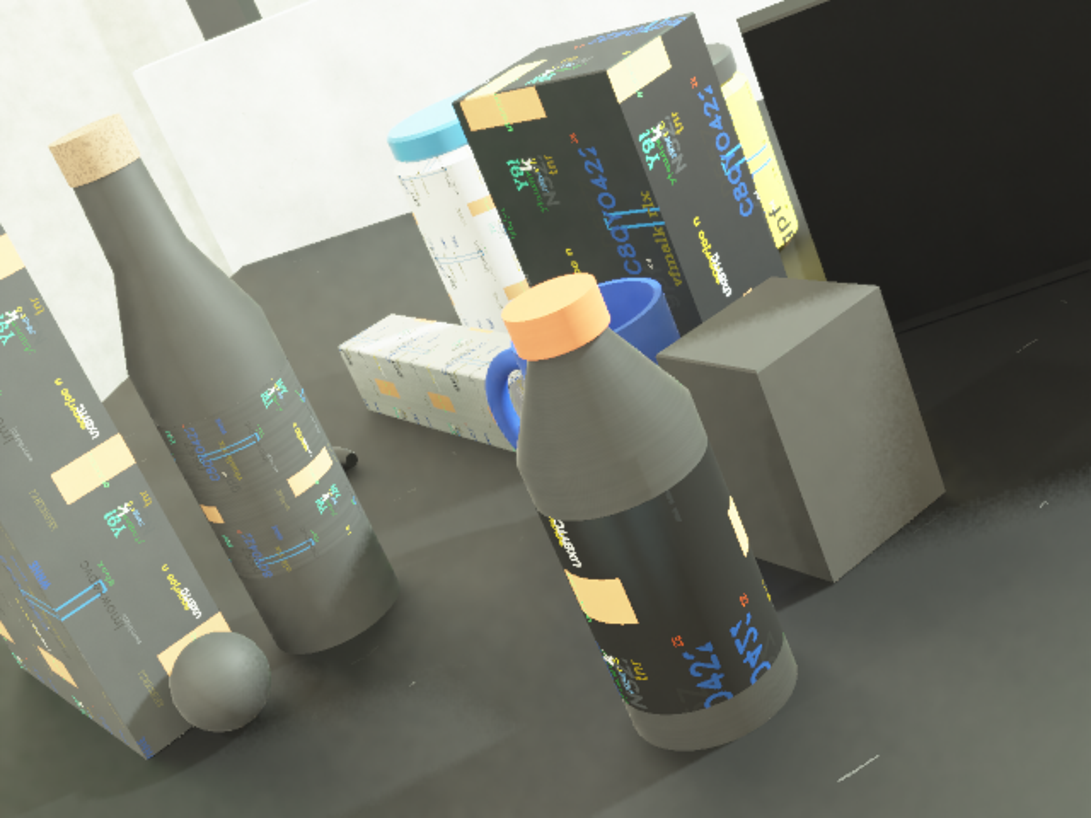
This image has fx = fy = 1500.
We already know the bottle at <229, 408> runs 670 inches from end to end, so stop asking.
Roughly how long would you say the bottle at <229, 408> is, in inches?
About 9.2 inches, going by the photo. Is 670 inches a typo?
